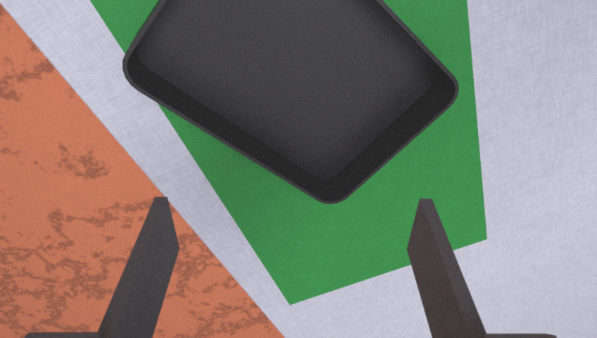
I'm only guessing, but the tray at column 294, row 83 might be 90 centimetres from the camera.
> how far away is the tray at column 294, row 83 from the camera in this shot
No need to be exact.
32 centimetres
